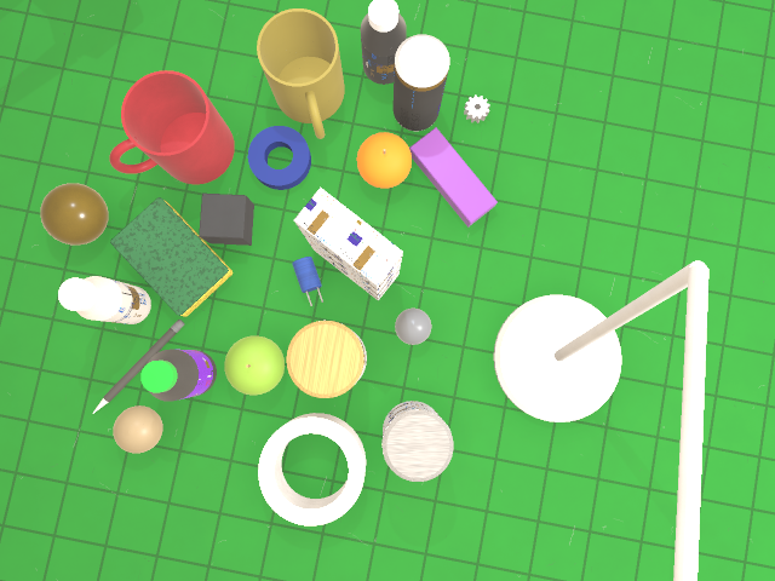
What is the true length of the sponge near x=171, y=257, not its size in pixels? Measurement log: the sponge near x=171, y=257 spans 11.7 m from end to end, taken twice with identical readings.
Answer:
About 11.7 cm, going by the photo. Is 11.7 m a typo?
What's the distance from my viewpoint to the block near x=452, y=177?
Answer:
approx. 73.7 cm
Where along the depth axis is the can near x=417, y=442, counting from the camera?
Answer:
approx. 61.4 cm
